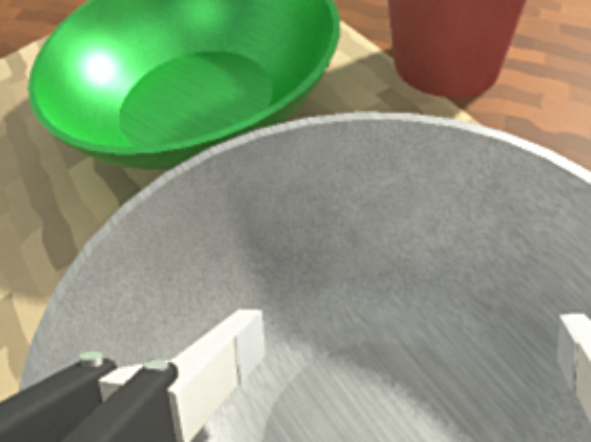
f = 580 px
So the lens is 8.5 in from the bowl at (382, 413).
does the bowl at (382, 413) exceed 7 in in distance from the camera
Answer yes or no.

Yes

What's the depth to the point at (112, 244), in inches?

7.9 in

